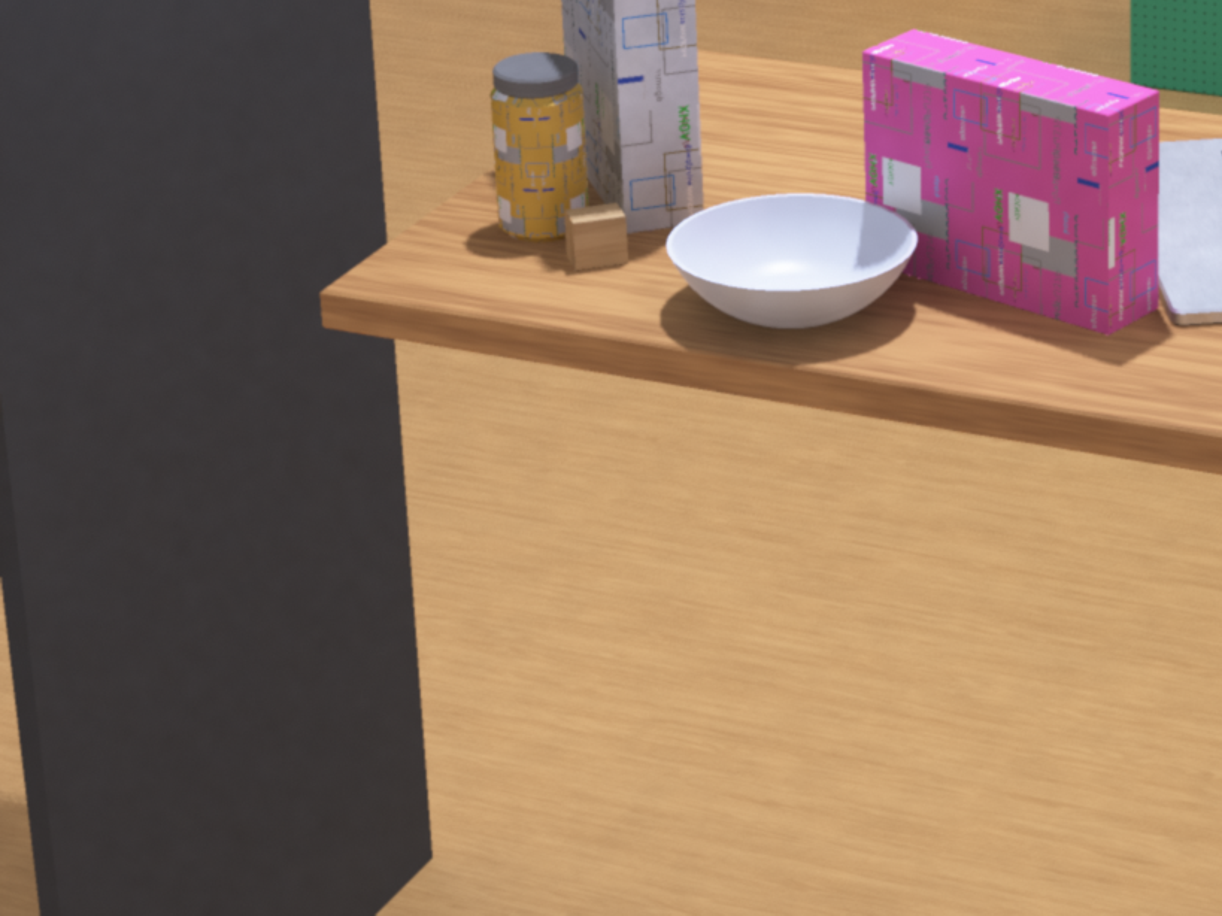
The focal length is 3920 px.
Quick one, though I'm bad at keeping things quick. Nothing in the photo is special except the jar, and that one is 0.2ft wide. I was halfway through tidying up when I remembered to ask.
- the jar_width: 0.2ft.
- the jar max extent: 0.4ft.
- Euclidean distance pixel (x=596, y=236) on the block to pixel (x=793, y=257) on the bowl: 0.4ft.
